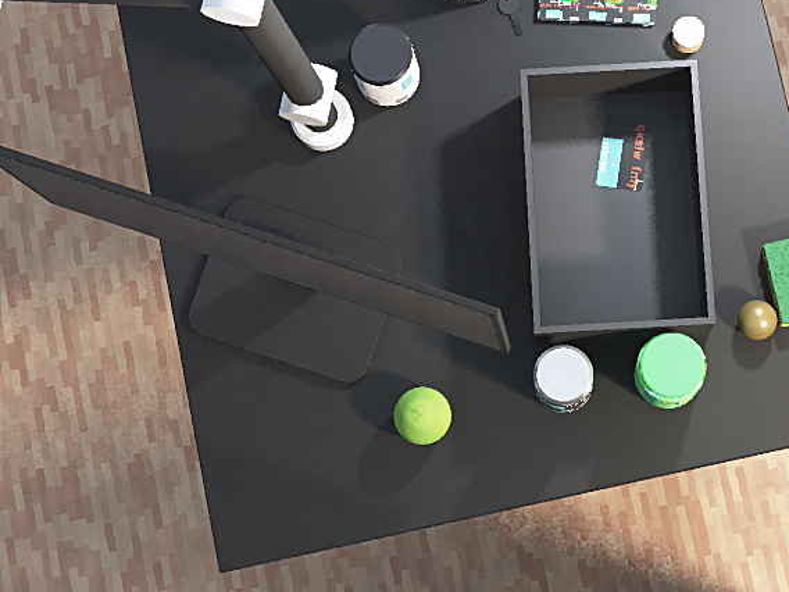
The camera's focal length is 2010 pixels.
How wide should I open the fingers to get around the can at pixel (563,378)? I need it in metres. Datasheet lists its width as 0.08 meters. 0.08 meters
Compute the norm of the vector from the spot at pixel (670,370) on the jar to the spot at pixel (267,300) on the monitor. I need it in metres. 0.6 meters
